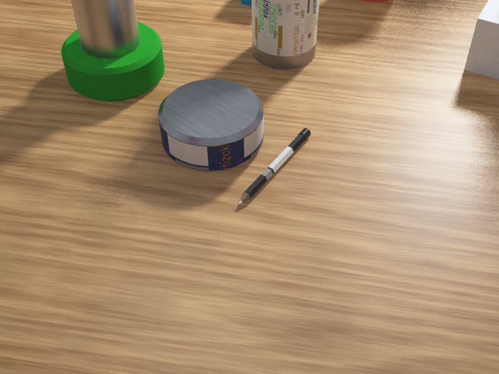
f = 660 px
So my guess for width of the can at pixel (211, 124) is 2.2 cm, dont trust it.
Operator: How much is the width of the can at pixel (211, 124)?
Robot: That'd be about 8.2 cm.
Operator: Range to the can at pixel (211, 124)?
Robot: The camera is 51.3 cm from the can at pixel (211, 124).
